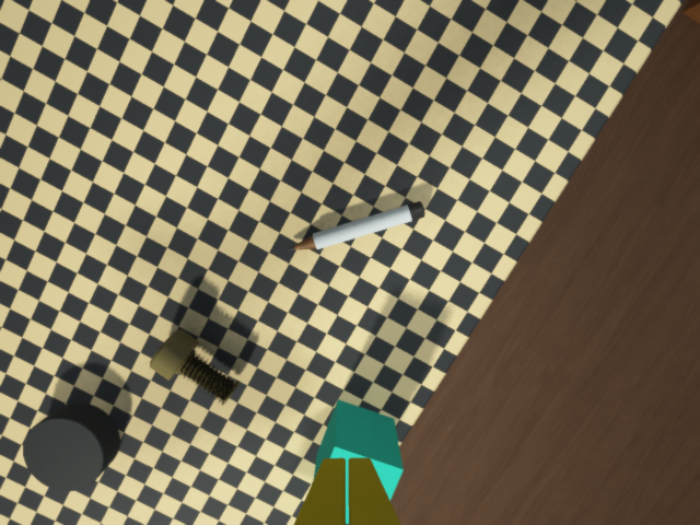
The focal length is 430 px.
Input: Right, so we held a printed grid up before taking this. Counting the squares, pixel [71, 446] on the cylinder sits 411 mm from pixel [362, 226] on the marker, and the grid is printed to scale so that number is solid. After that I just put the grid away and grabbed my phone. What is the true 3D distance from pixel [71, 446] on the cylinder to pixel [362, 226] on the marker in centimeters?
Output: 41.1 centimeters
